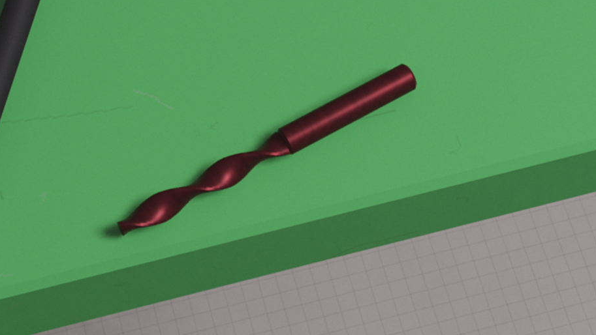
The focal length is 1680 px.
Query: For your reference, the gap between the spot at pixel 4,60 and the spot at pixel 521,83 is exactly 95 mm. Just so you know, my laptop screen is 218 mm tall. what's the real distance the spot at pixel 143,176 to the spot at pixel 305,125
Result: 31 mm
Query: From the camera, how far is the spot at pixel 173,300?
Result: 942 mm
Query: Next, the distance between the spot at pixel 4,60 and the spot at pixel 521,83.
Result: 95 mm
